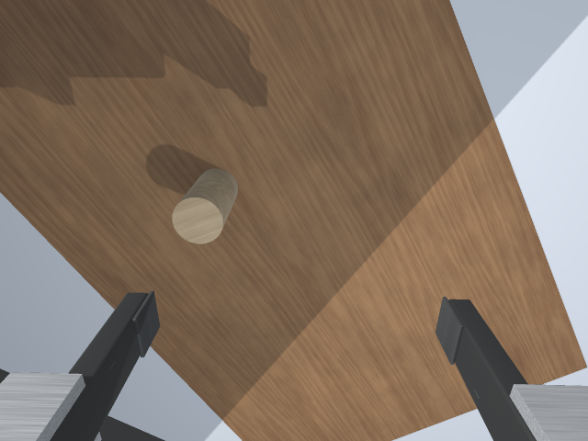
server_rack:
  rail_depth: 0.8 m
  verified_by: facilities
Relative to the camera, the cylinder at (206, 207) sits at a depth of 0.25 m.
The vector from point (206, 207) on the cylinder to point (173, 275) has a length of 0.13 m.
